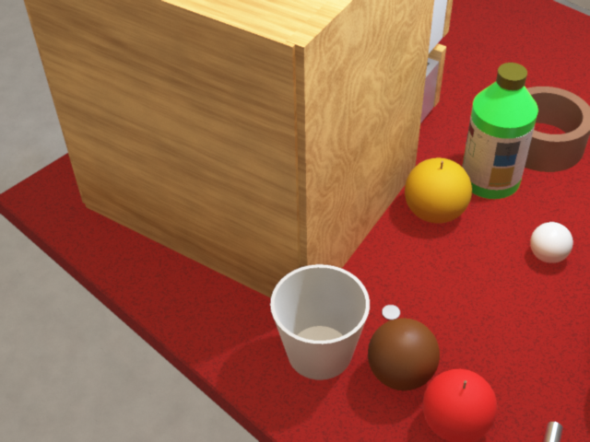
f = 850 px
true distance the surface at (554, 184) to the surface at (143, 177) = 19 inches.
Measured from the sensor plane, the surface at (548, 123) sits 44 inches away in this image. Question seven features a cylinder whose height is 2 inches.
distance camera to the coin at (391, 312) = 36 inches.
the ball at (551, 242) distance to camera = 37 inches.
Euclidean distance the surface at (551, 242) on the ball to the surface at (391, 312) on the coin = 8 inches.
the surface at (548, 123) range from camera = 44 inches.
